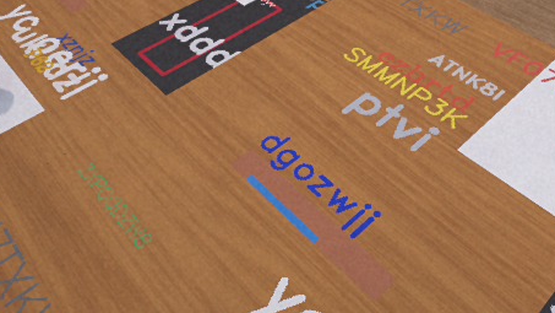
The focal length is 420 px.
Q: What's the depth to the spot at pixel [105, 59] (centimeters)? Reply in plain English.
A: The distance from the camera to the spot at pixel [105, 59] is 37.6 cm.
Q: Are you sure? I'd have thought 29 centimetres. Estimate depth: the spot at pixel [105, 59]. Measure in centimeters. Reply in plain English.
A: The depth of the spot at pixel [105, 59] is 37.6 cm.
